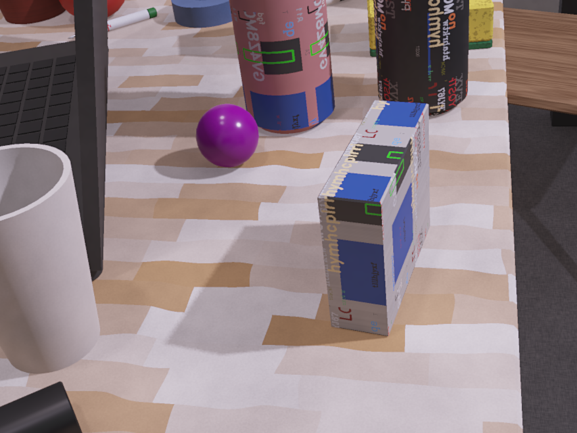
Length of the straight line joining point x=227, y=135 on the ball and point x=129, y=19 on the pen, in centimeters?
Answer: I'd say 30.6 centimetres.
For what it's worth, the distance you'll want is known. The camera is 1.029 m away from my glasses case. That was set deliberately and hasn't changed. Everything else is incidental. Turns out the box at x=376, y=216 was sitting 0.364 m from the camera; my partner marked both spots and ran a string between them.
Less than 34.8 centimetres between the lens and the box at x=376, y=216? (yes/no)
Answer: No.
